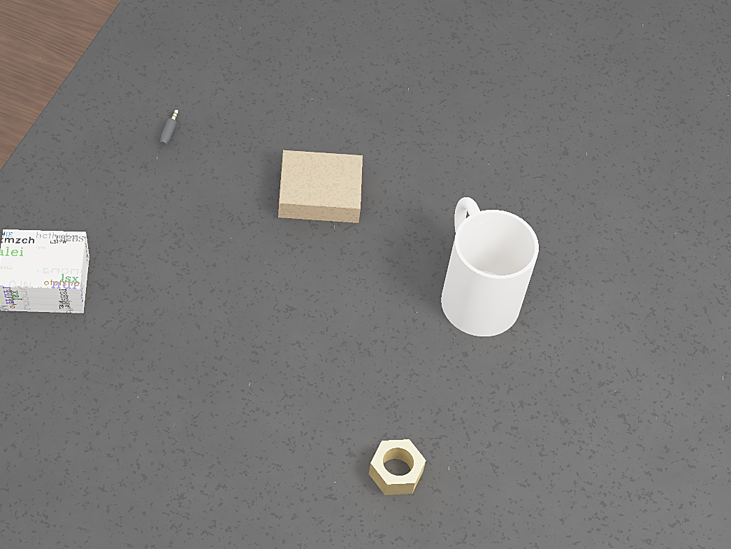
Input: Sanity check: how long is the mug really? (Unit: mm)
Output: About 110 mm.
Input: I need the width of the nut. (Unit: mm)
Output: About 39 mm.
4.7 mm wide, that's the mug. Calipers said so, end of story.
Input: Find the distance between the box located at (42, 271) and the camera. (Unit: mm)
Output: About 1253 mm.
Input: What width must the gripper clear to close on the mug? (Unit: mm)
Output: Roughly 66 mm. The 4.7 mm figure must have the wrong number or unit.
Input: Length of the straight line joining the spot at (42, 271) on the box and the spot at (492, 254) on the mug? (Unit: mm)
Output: About 387 mm.
